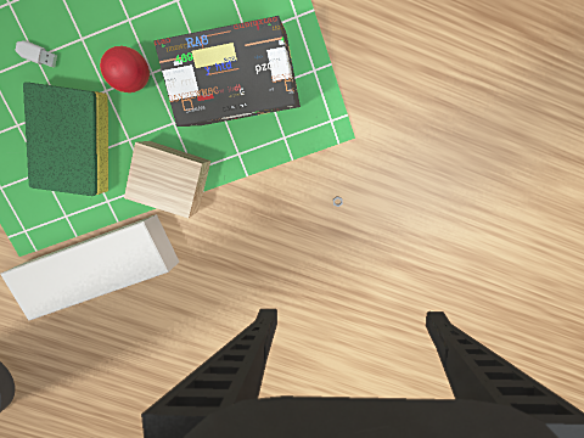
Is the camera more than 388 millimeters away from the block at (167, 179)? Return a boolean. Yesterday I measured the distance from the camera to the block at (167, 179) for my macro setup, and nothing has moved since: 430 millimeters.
true
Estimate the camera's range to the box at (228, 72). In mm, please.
about 361 millimeters
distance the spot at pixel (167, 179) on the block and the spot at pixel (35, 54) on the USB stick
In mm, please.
about 194 millimeters
